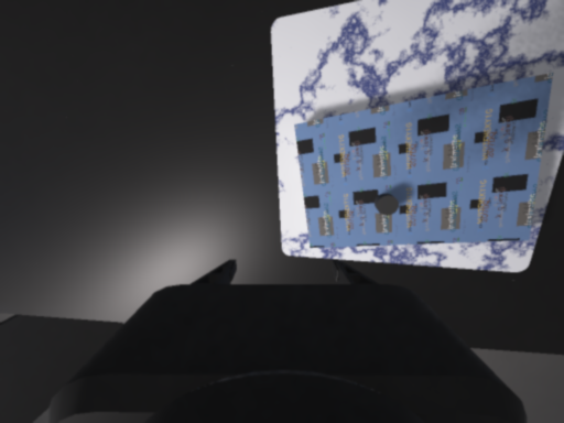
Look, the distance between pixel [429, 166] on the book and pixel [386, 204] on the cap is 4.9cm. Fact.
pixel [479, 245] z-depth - 20.9cm
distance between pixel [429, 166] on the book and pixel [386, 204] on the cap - 4.9cm
